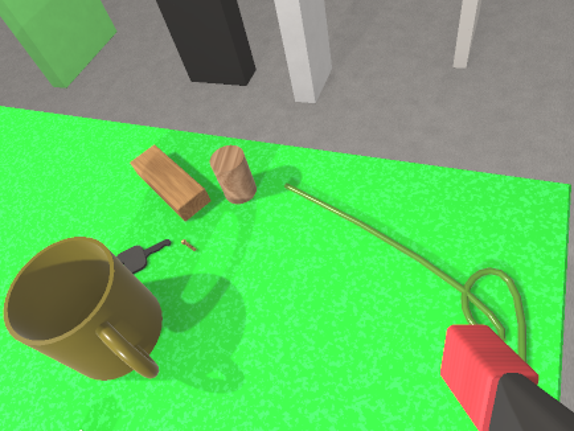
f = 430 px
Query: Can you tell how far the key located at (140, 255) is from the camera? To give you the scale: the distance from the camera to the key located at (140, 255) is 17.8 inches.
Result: 17.8 inches
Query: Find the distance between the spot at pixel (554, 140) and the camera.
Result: ~68.2 inches
